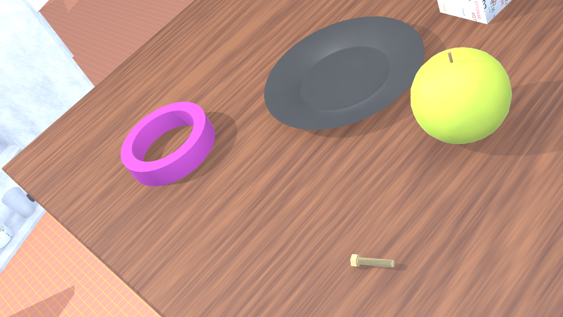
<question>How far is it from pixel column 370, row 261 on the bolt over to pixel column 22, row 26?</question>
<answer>It comes to 146.9cm.</answer>
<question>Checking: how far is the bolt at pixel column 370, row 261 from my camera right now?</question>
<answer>That's 48.1cm.</answer>
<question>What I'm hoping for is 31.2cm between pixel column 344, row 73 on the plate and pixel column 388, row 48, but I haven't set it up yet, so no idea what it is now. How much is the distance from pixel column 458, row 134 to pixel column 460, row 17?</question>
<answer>Roughly 20.5cm.</answer>
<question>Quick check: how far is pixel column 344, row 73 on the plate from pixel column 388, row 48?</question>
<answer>approx 5.3cm</answer>
